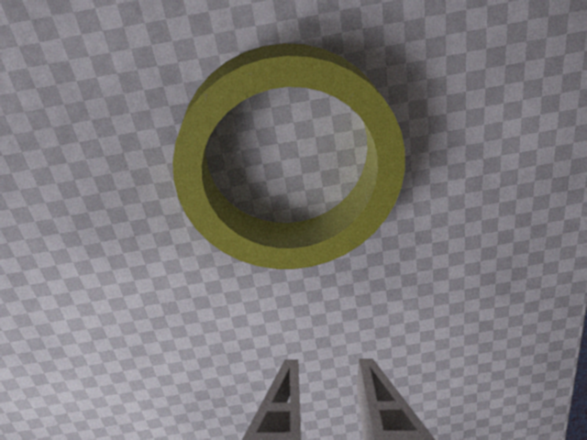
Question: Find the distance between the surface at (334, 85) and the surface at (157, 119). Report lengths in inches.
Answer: 3.2 inches

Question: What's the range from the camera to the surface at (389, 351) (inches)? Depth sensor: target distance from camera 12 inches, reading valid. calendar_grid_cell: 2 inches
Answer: 12 inches

